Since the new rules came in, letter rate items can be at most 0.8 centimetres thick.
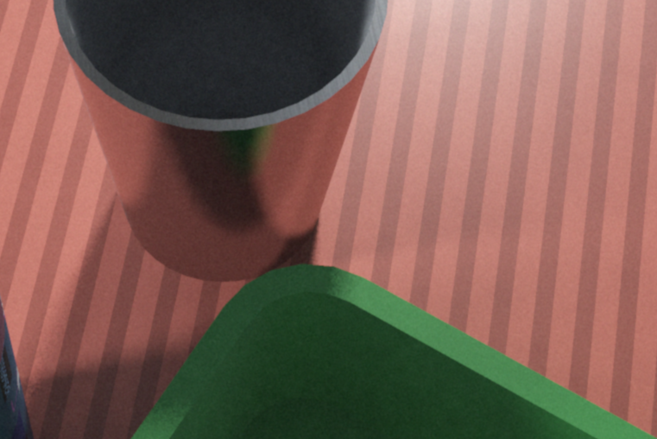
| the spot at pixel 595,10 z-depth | 58 centimetres |
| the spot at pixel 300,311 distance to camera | 46.5 centimetres |
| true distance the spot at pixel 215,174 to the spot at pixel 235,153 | 1.3 centimetres |
